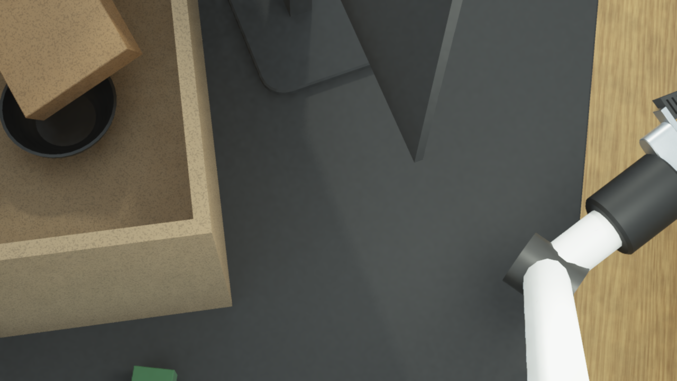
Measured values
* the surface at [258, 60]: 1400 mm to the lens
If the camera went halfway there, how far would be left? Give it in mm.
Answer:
700 mm
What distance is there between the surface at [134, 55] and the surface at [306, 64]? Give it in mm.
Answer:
234 mm
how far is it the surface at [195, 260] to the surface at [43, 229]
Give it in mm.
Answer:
307 mm
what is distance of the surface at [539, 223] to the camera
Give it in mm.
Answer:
1339 mm
